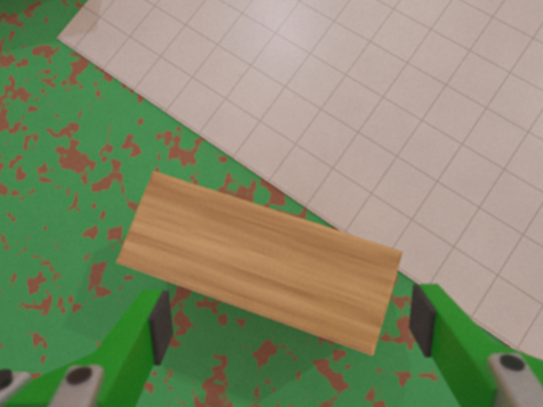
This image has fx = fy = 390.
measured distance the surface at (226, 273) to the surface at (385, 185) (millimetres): 101
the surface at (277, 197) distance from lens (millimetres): 215
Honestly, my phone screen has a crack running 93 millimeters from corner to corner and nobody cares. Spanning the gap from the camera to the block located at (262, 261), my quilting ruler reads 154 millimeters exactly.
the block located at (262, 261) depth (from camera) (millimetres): 154
